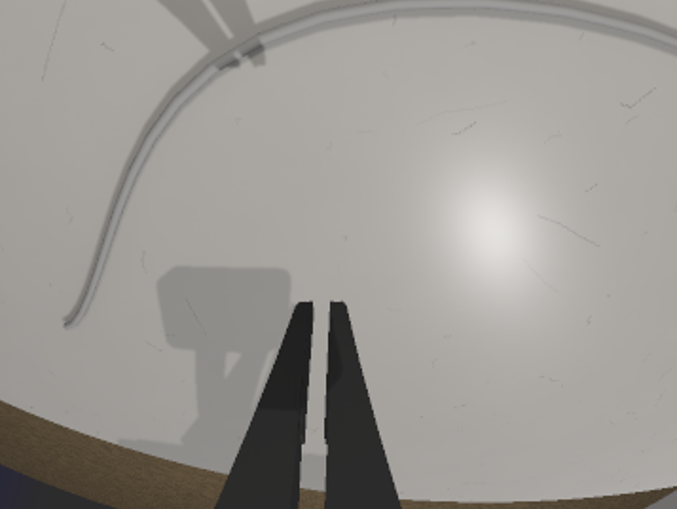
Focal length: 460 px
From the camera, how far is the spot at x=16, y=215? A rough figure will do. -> The spot at x=16, y=215 is at a depth of 7 inches.
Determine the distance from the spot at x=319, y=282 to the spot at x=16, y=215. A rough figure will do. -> The vector from the spot at x=319, y=282 to the spot at x=16, y=215 has a length of 6 inches.
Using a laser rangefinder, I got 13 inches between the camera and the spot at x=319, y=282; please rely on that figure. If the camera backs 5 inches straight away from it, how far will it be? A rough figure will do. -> Going by the figure you gave, it's 18 inches.
